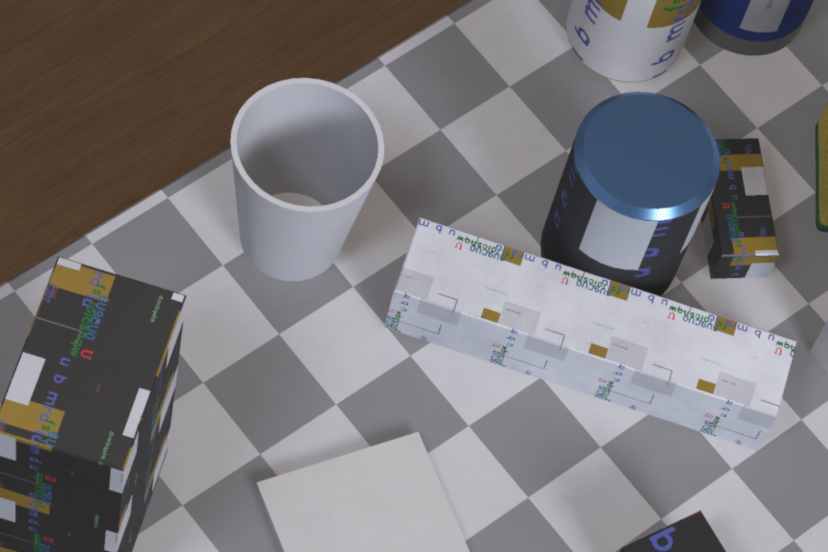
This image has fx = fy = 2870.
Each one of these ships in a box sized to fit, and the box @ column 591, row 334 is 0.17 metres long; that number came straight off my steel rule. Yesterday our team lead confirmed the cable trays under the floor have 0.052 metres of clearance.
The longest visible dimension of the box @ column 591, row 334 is 0.17 metres.
